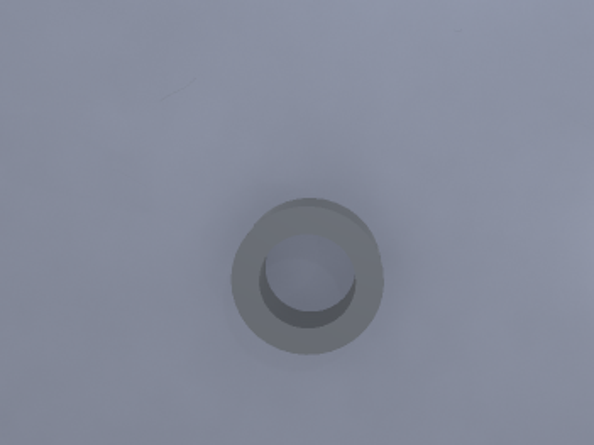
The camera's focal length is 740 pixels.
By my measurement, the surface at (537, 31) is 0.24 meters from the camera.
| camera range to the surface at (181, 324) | 0.266 meters. |
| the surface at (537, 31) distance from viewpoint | 0.24 meters. |
